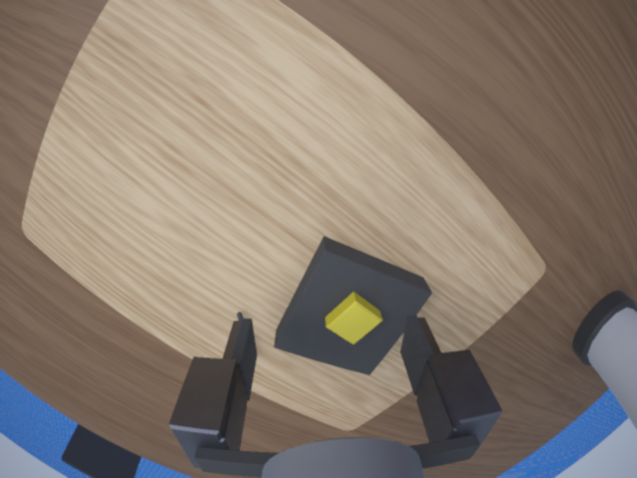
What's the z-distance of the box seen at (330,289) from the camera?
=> 18.6 cm
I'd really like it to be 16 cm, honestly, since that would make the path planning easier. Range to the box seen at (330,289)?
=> 18.6 cm
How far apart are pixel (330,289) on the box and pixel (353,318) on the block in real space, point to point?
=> 2.2 cm
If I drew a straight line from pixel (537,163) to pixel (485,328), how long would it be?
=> 13.6 cm
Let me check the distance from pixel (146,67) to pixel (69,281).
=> 18.2 cm
